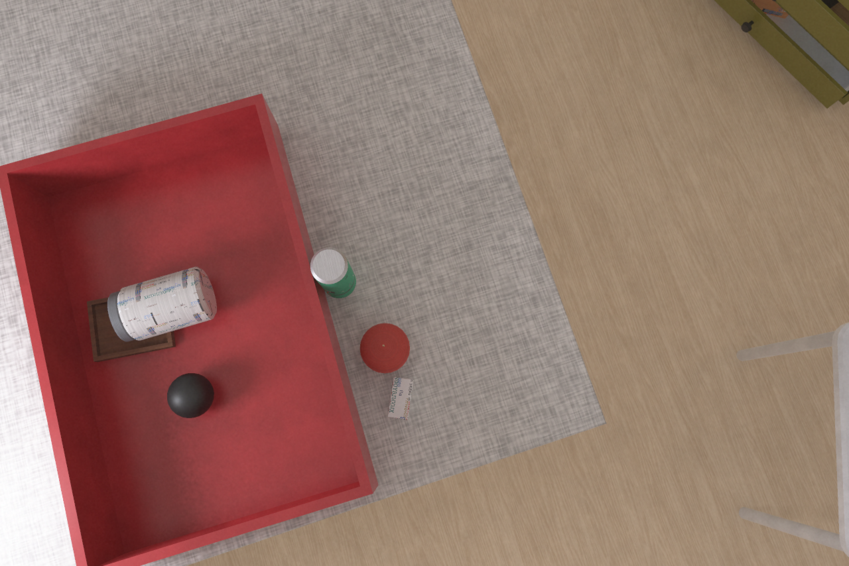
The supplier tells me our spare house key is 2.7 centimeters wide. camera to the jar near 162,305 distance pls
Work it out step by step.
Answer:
True size ≈ 8.1 cm
Opposite edges: (154, 278), (169, 331)
Apparent size = √((169 − 154)² + (331 − 278)²) = 55 px
Focal length ≈ 720 px
Distance = focal length × true size ÷ apparent size = 720 × 8.1 ÷ 55 = 106.0 cm
